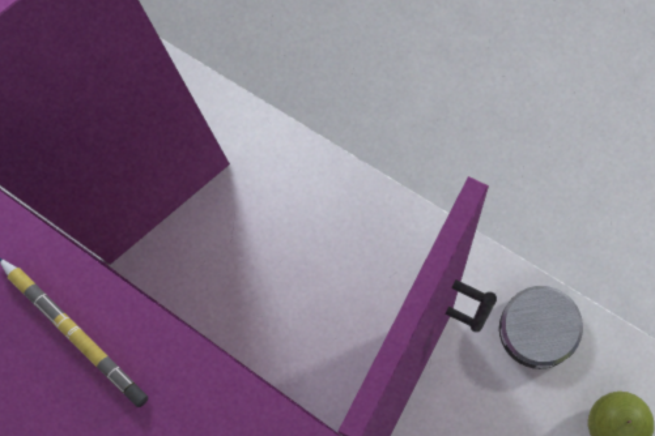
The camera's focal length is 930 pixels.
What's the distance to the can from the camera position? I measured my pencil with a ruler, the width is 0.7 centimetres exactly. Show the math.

Real span: about 8.5 cm
Edges: (500, 327), (582, 327)
Span in pixels = 582 - 500 = 82 px
Distance from the camera = focal length * real span / span in pixels = 930 * 8.5 / 82 = 96.4 cm
